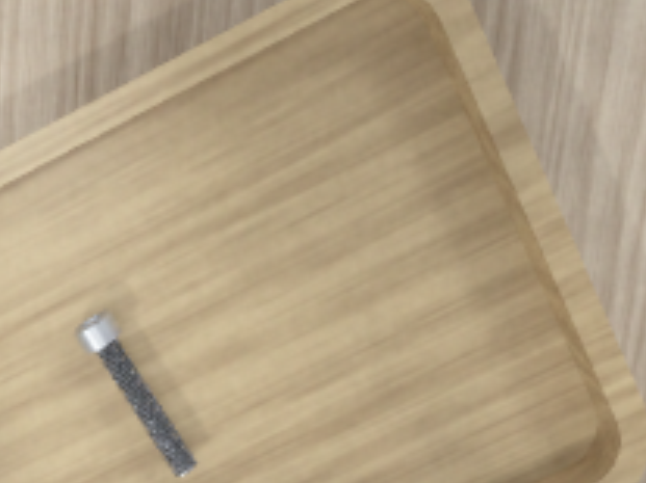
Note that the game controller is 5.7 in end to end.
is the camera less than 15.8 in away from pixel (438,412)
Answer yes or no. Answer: yes
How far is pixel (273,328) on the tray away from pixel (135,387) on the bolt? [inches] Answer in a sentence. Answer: Measured in 3D, the distance from pixel (273,328) on the tray to pixel (135,387) on the bolt is 1.3 in.
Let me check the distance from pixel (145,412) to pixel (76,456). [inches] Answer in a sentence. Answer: Between pixel (145,412) and pixel (76,456), the distance is 0.8 in.
